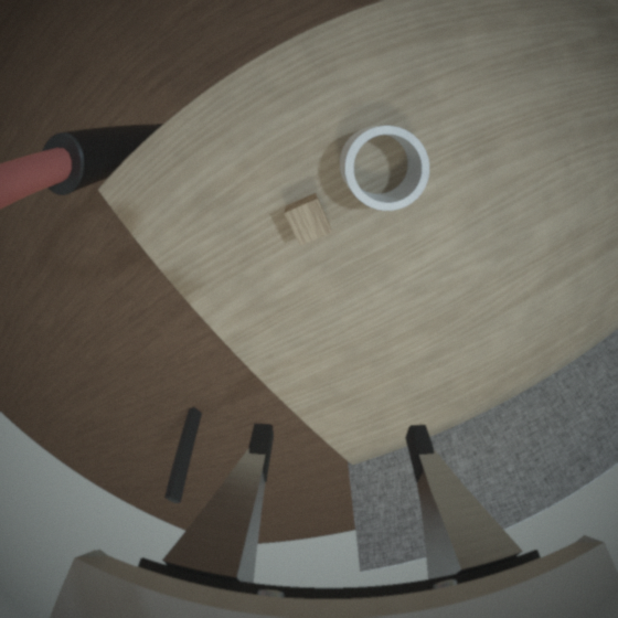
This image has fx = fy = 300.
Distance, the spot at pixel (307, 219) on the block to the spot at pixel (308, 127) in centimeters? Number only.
10.9

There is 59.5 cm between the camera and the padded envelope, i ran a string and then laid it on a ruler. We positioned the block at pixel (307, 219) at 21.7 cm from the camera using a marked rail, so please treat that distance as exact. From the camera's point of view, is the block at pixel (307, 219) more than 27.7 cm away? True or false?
false

